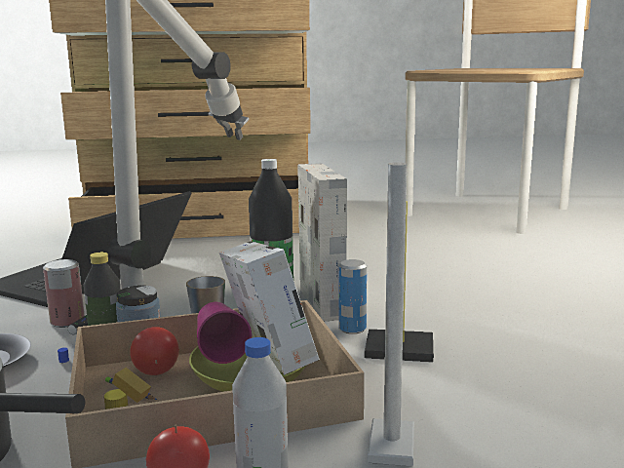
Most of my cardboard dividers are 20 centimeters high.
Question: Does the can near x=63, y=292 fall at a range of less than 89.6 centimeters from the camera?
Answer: nope

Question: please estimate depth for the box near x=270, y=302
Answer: 92.4 centimeters

